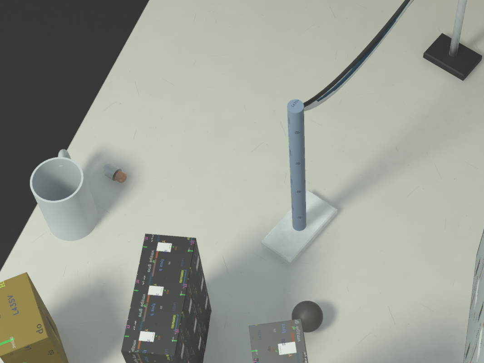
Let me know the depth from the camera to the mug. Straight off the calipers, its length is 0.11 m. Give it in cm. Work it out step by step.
Physical size ≈ 11.0 cm, as given
Edges: (47, 160), (83, 237)
Size in pixels = sqrt((83 - 47)^2 + (237 - 160)^2) = 85 px
Focal length ≈ 1020 px
Distance = focal length * physical size / size in pixels = 1020 * 11.0 / 85 = 132.0 cm
